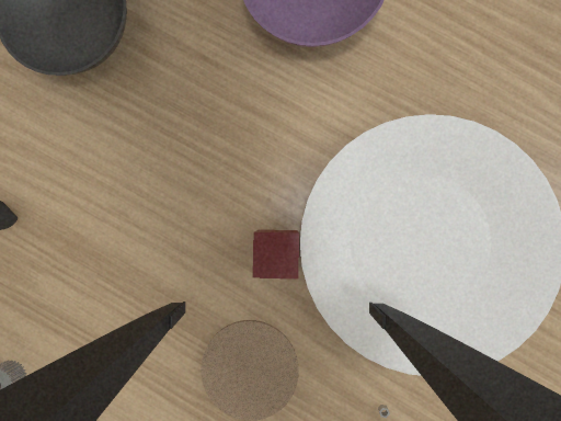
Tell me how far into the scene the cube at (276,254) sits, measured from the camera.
about 9.3 inches
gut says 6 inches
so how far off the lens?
about 9.3 inches
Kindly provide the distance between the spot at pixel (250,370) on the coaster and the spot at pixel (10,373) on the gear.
about 9.9 inches
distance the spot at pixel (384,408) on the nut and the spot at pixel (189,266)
about 9.9 inches
